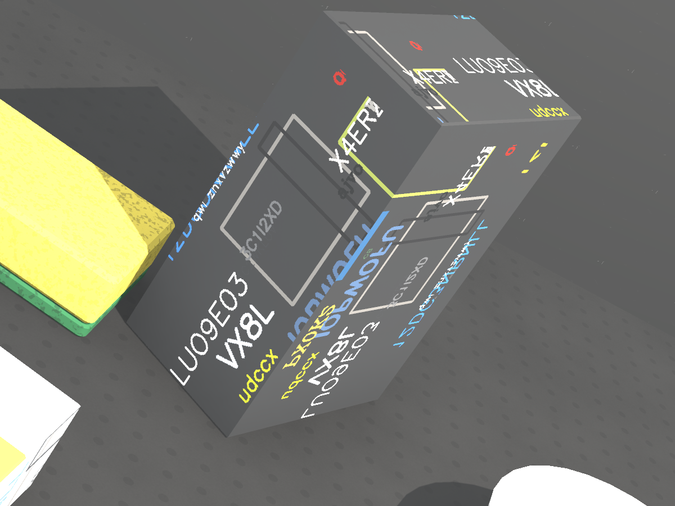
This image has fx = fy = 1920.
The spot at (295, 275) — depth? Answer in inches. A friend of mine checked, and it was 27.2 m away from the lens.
I think there's been a mix-up: it looks like 27.2 inches, not 27.2 m.
